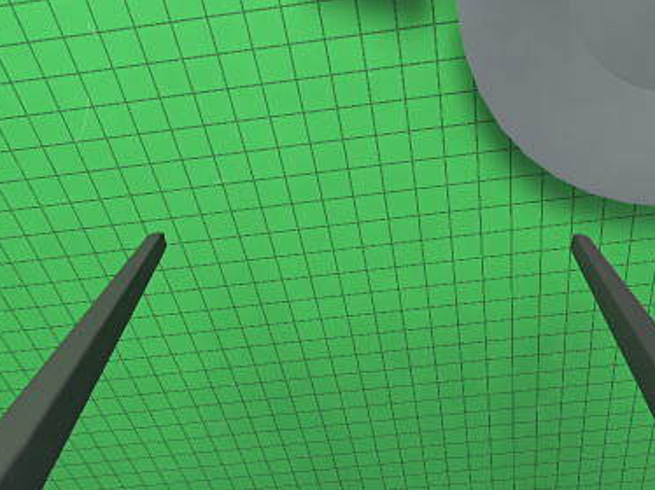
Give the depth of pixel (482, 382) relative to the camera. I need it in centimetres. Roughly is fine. Pixel (482, 382) is at a depth of 26 cm.
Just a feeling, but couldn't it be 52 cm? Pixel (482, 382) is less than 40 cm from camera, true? yep
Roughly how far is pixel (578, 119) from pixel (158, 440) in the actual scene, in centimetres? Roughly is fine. A straight line from pixel (578, 119) to pixel (158, 440) would be 26 cm long.
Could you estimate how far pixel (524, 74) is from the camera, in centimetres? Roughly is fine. The camera sees pixel (524, 74) at a depth of 16 cm.
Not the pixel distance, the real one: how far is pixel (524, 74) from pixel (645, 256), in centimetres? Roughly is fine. In the real scene, pixel (524, 74) and pixel (645, 256) are separated by 11 cm, point to point.
